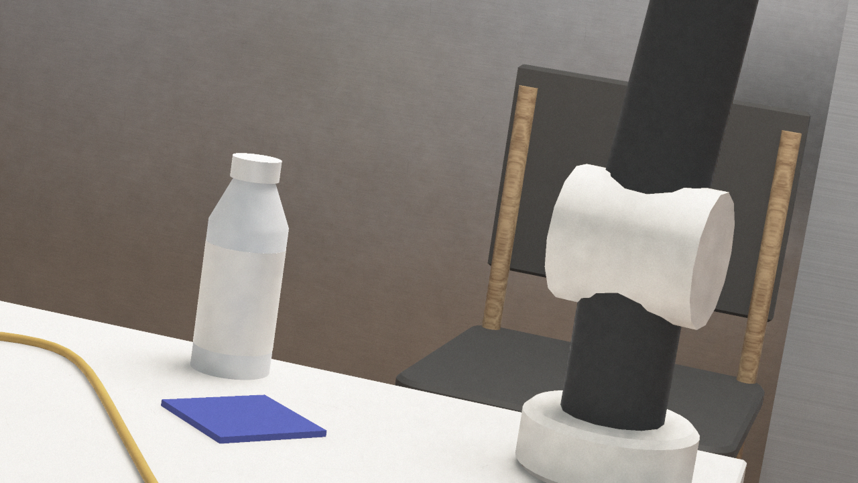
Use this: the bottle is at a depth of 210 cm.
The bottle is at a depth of 210 cm.
